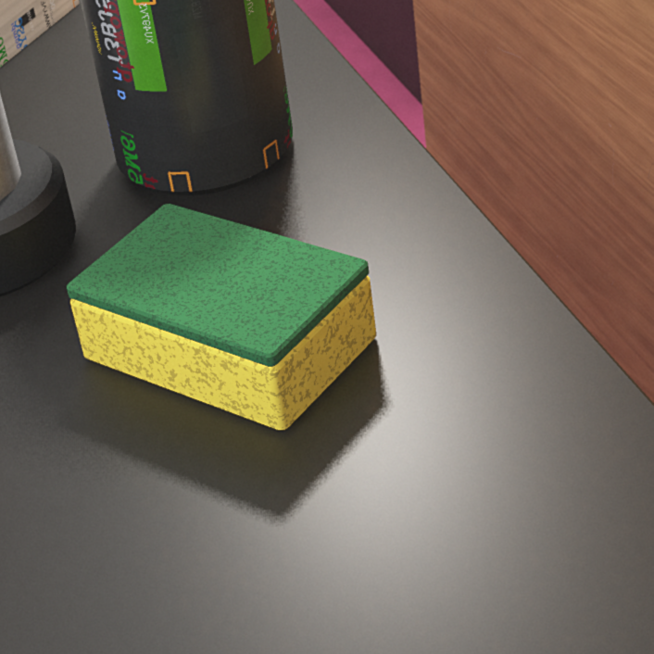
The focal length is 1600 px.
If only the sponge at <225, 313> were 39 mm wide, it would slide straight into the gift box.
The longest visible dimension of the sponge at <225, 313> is 106 mm.
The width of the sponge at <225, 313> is 71 mm.
